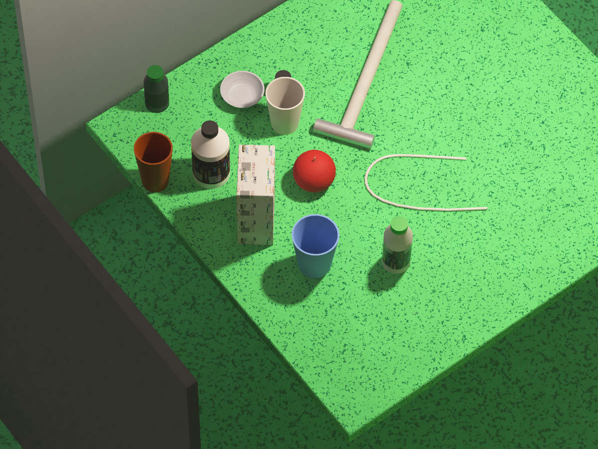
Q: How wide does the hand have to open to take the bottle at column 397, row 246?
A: 0.05 m
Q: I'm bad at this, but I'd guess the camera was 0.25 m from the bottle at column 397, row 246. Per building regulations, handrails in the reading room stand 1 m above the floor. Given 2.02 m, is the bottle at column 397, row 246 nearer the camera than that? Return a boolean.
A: false
